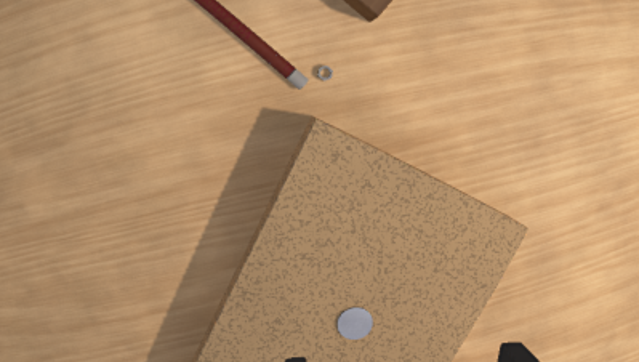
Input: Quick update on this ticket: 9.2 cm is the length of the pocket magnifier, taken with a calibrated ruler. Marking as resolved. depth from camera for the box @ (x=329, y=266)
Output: The camera is 35.2 cm from the box @ (x=329, y=266).
